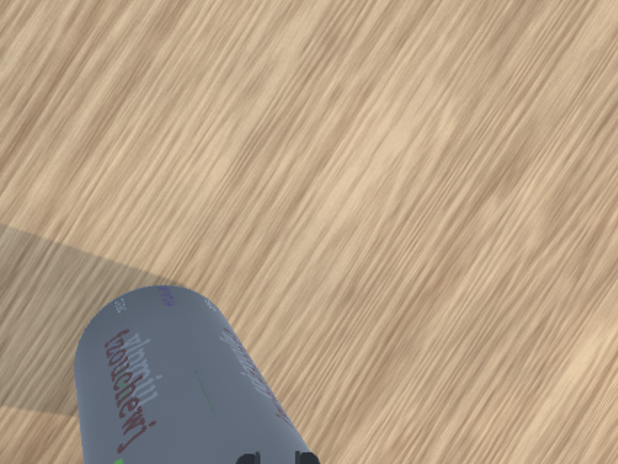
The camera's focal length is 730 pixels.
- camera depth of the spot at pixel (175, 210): 0.242 meters
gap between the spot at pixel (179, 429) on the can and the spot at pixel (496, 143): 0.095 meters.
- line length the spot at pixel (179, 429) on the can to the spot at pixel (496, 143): 0.095 meters
